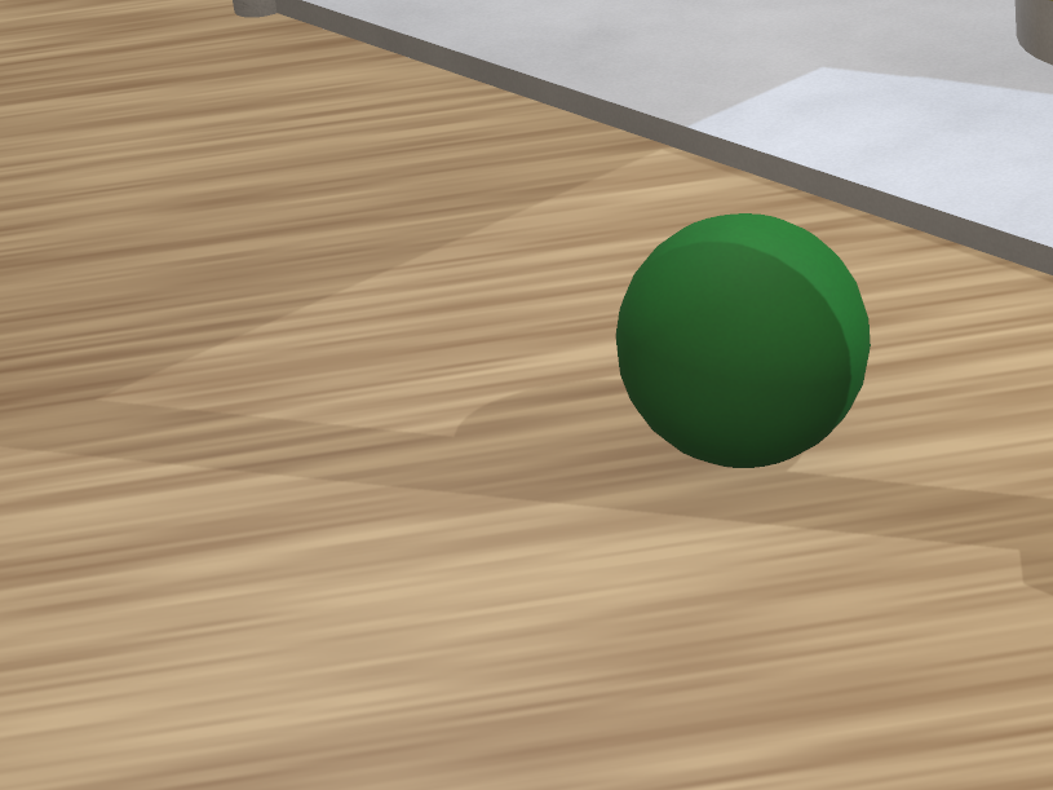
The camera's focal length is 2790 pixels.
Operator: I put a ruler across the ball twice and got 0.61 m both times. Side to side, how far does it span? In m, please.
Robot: I think there's been a mix-up: it looks like 0.042 m, not 0.61 m.
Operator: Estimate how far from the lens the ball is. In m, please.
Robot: 0.449 m
